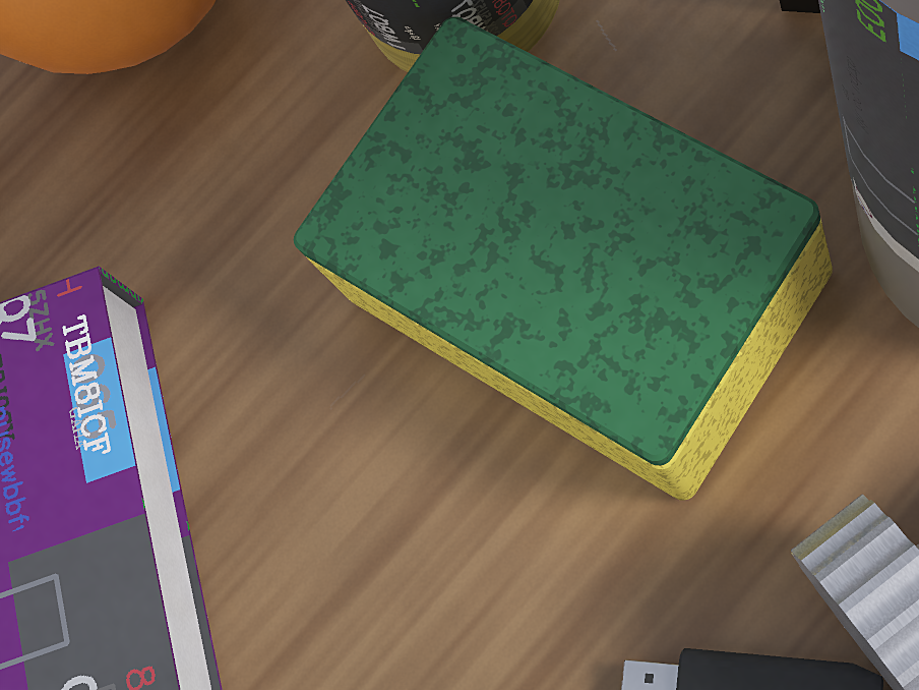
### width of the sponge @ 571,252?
0.068 metres

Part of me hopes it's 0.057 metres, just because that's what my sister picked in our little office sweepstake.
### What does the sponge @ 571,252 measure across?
0.068 metres

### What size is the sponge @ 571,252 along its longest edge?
0.103 metres

